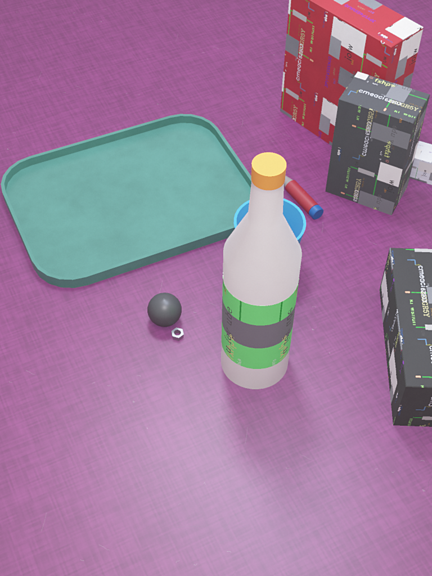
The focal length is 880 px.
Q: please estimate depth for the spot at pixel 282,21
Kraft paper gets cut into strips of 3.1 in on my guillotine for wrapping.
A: 55.5 in
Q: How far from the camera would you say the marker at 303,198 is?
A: 44.6 in
